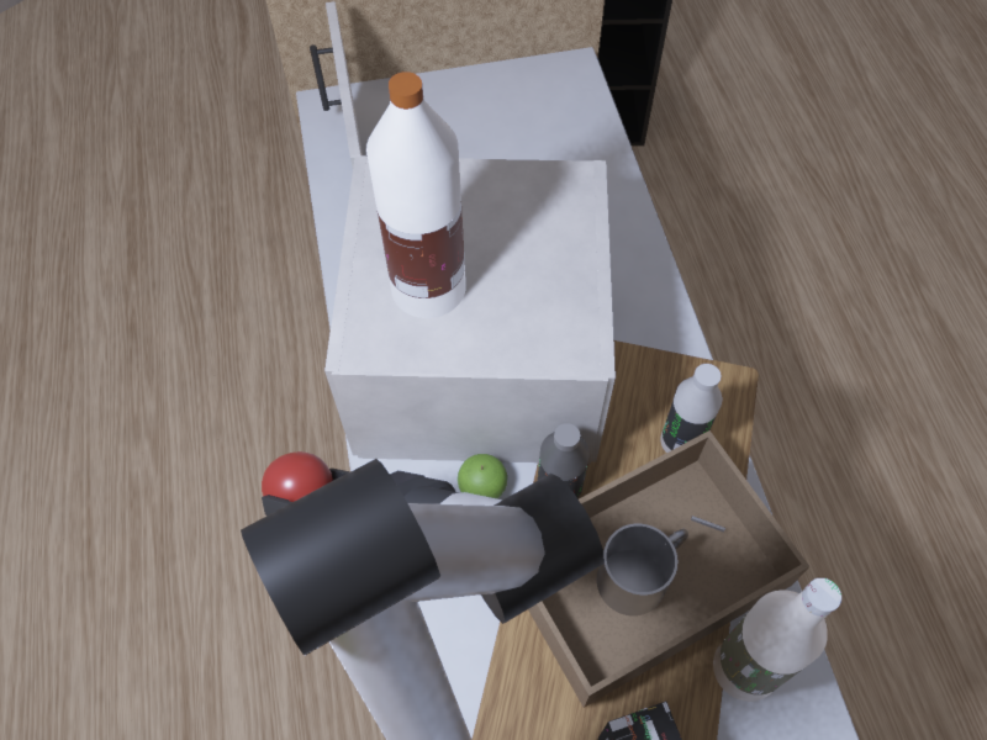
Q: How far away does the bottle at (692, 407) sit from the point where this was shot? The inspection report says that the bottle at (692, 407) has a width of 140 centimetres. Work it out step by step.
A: 140 centimetres can't be right, so I'll go by the picture.
True size ≈ 5.4 cm
Opposite edges: (672, 402), (715, 418)
Size in the image = sqrt((715 - 672)^2 + (418 - 402)^2) = 46 px
Focal length ≈ 920 px
Depth = focal length * true size / size in the image = 920 * 5.4 / 46 = 108.0 cm
